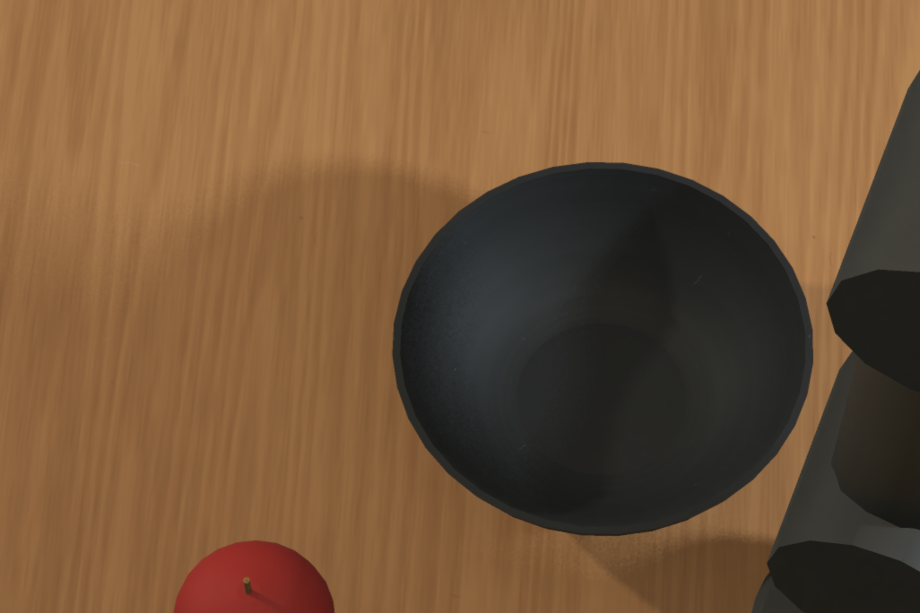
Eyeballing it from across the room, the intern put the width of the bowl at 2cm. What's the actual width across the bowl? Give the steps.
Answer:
Depth ≈ 134.4 cm
Opposite edges: (393, 349), (812, 349)
Size in pixels = 812 − 393 = 419 px
Focal length ≈ 3510 px
Physical size = depth × size in pixels ÷ focal length = 134.4 × 419 ÷ 3510 = 16.0 cm
